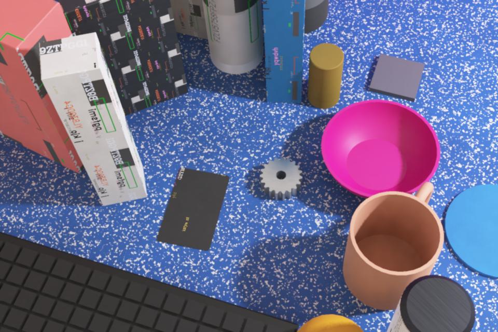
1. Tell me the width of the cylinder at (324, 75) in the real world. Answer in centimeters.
3.4
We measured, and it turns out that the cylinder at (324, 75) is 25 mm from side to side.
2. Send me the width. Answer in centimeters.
2.5
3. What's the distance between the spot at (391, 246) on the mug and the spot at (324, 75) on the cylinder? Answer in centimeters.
13.7
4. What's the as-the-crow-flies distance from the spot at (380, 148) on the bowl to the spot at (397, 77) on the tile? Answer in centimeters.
7.1
